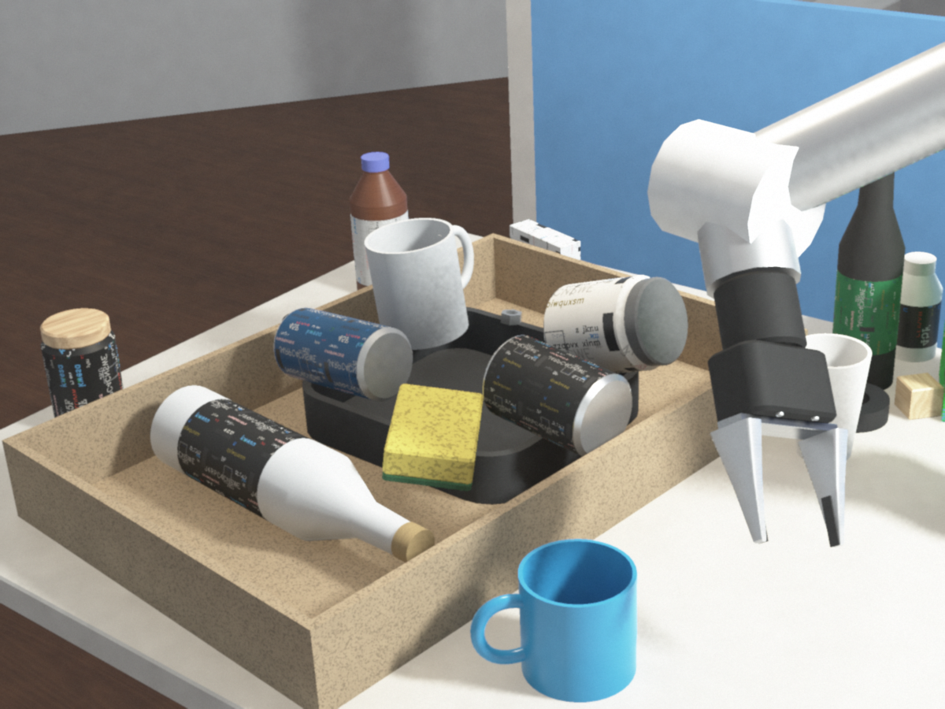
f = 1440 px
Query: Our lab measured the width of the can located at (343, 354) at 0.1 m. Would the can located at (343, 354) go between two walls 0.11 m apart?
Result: yes
